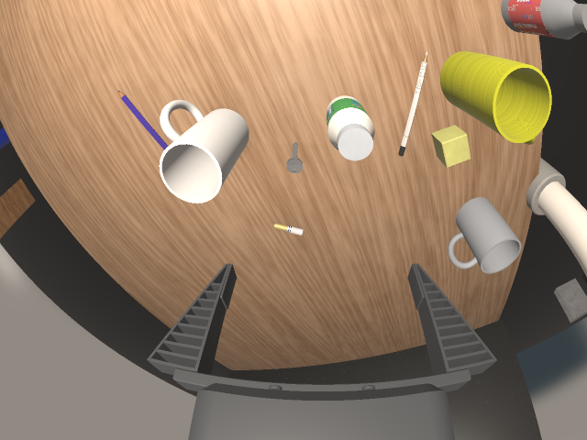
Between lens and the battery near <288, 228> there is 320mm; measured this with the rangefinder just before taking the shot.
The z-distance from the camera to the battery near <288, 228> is 320mm.
